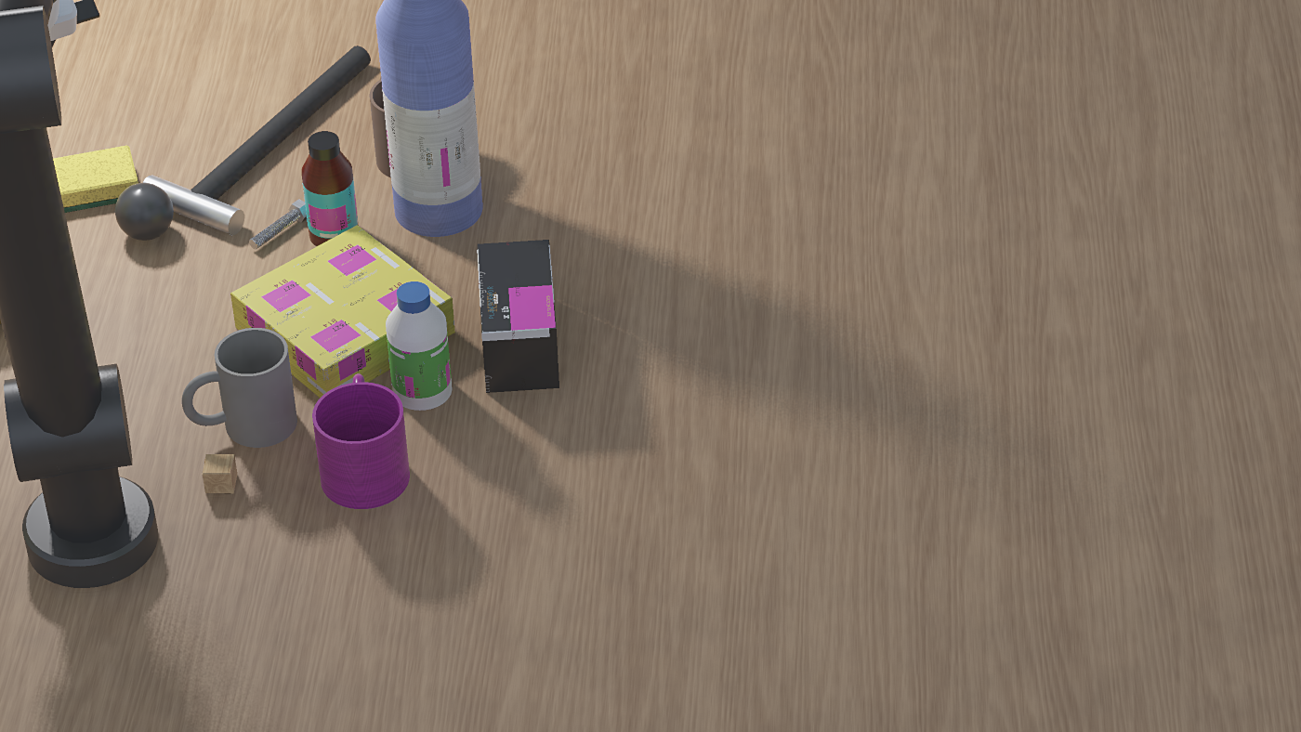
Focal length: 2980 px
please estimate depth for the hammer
9.9 ft
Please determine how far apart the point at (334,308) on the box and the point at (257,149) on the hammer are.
1 ft
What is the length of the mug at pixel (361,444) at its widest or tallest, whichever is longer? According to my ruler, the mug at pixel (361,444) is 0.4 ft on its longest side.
0.4 ft
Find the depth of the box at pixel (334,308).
9.5 ft
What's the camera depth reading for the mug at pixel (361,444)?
8.8 ft
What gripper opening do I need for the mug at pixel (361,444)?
0.3 ft
